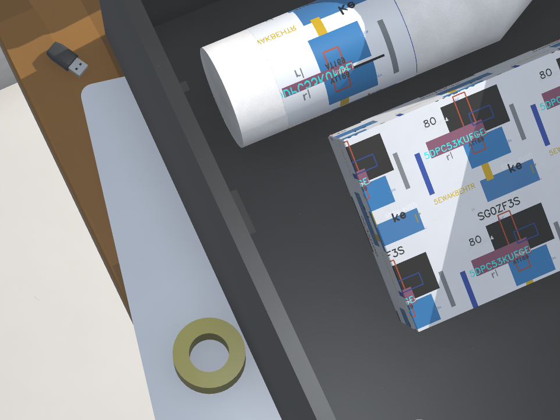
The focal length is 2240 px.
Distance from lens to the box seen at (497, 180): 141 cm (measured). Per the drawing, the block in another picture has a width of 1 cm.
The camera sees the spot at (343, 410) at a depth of 144 cm.
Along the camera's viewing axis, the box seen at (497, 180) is 141 cm out.
